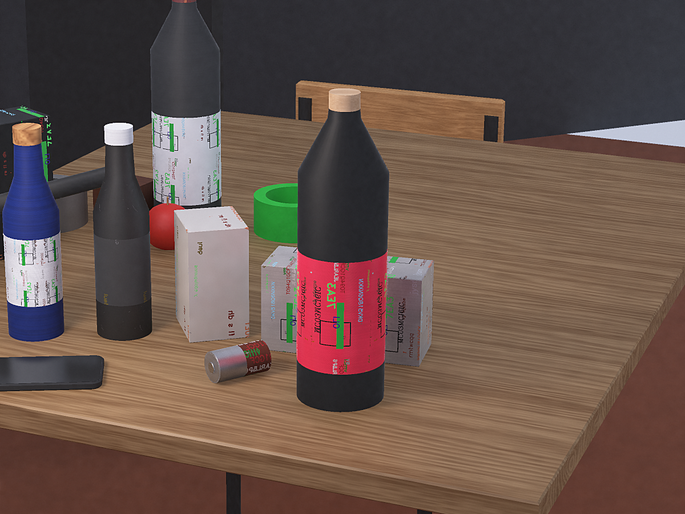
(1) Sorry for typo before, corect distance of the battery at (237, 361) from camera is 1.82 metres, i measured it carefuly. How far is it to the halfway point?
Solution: 0.91 metres.
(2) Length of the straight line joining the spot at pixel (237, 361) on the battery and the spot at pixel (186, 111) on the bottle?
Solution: Approx. 0.54 metres.
